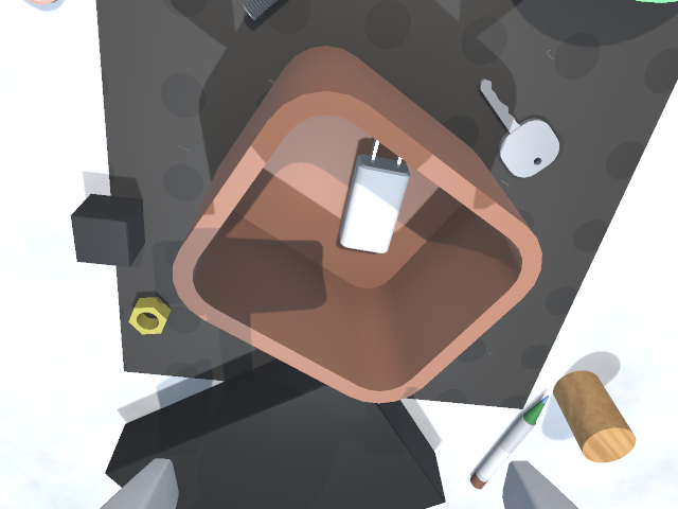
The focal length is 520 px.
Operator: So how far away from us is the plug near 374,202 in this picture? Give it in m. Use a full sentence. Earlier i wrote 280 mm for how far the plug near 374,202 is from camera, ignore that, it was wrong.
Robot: The range from the camera to the plug near 374,202 is 0.256 m.
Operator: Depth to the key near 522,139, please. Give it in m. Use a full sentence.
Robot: The camera is separated from the key near 522,139 by 0.26 m.
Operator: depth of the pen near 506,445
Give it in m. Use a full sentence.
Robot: Measured from the camera, the pen near 506,445 is 0.37 m away.
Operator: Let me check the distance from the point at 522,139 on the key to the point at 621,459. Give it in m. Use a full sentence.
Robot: The straight-line distance between the point at 522,139 on the key and the point at 621,459 is 0.279 m.
